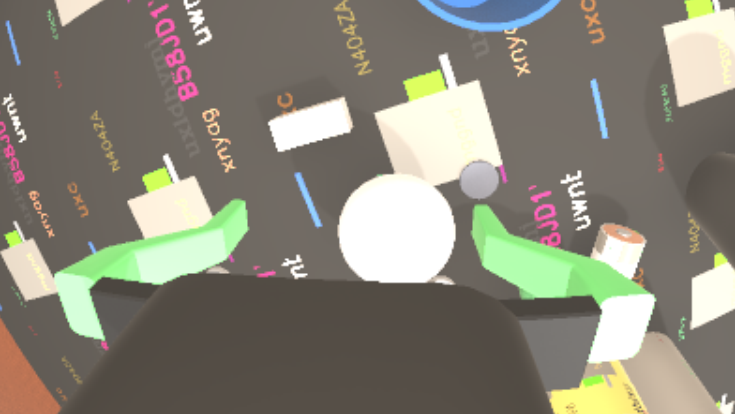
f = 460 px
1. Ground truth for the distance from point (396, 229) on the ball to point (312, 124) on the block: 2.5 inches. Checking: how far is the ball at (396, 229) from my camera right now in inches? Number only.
7
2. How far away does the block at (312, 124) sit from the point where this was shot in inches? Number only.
8
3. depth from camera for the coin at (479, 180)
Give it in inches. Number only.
8.5
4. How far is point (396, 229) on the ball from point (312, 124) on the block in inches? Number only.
2.5
